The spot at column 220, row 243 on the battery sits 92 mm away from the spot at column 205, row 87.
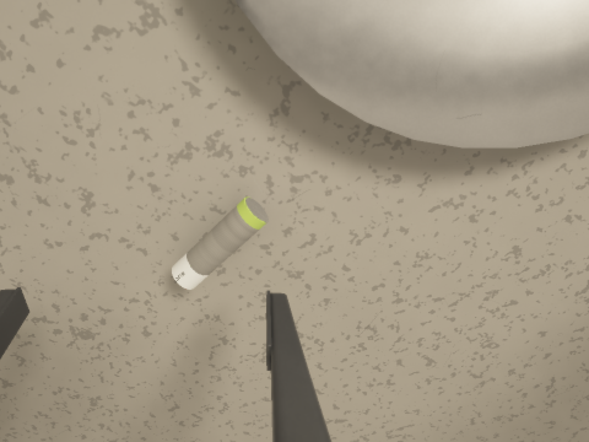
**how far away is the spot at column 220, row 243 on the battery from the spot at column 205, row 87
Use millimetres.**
92 mm

